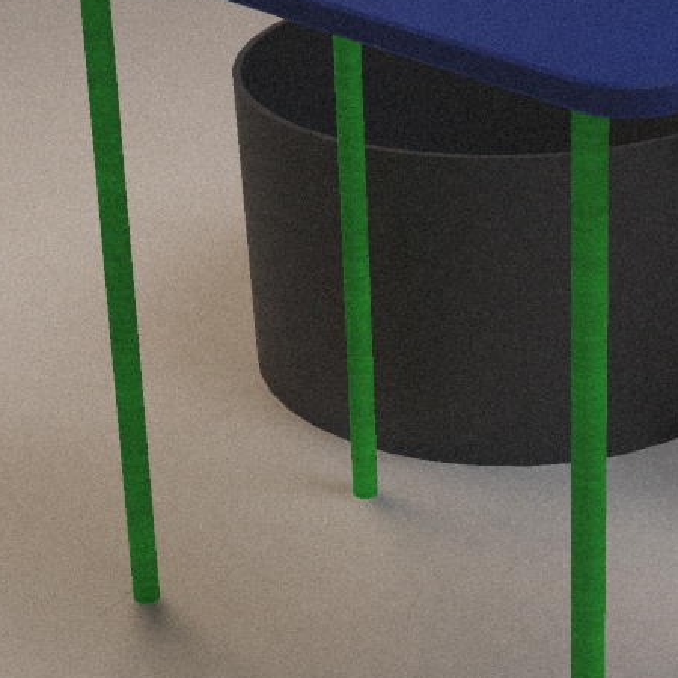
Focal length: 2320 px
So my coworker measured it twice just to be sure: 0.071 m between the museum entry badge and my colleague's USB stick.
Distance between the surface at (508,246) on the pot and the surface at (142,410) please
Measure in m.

approx. 0.14 m

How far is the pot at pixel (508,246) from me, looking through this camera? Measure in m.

approx. 0.765 m

